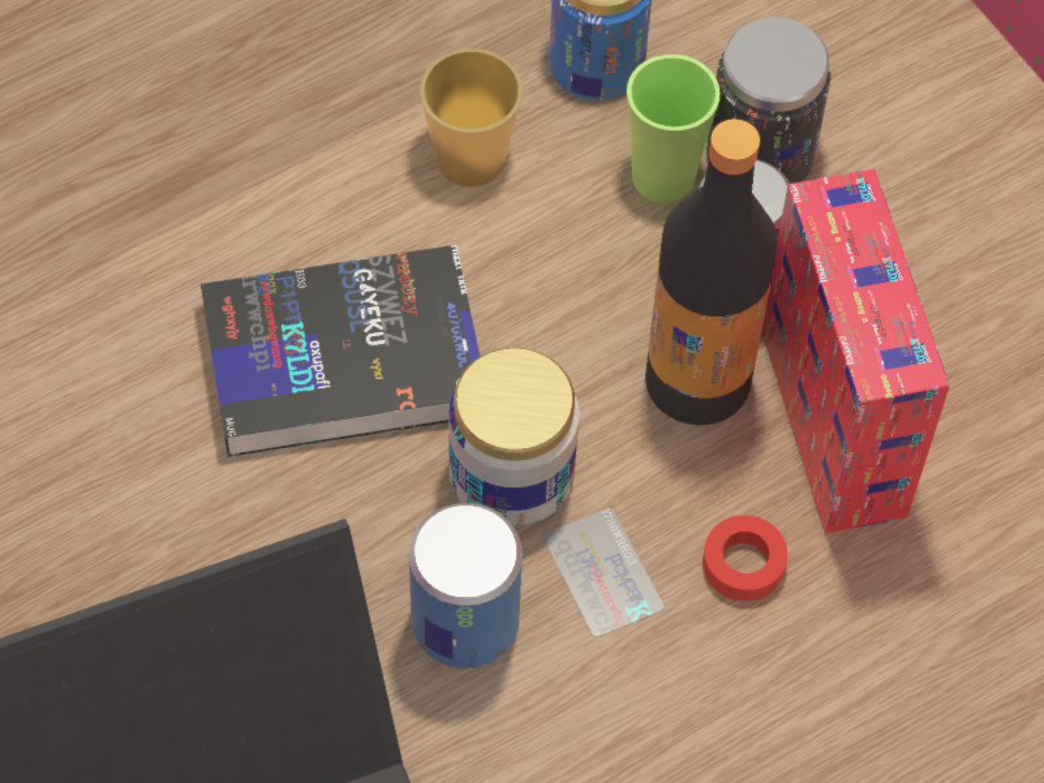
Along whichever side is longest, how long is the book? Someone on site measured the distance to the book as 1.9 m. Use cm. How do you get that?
Depth = 190.0 cm (as stated)
Edge pixels: (213, 370), (473, 329)
Apparent size = √((473 - 213)² + (370 - 329)²) = 263 px
Focal length ≈ 2750 px
Physical size = depth × apparent size / focal length = 190.0 × 263 / 2750 = 18.2 cm
